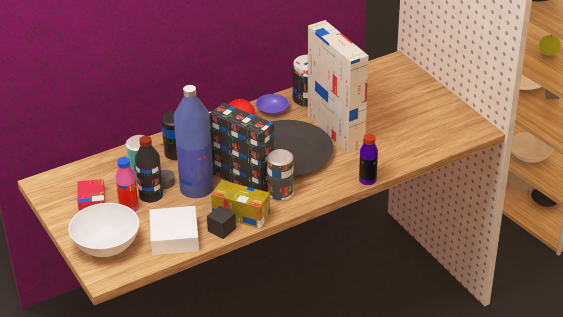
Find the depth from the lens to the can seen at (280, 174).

9.4 feet

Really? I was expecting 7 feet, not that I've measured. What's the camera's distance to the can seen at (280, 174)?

9.4 feet

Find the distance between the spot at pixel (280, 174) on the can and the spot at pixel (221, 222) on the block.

0.7 feet

